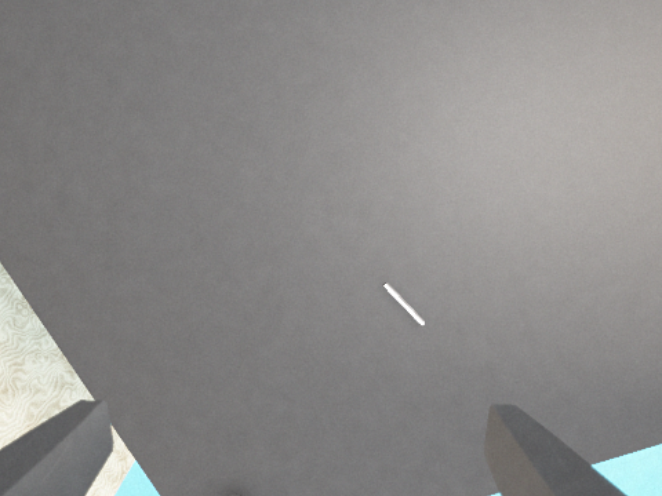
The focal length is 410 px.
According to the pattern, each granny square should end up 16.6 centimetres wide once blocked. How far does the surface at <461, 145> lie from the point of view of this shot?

Somewhere near 28.7 centimetres.

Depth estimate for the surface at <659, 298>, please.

Approximately 31.9 centimetres.

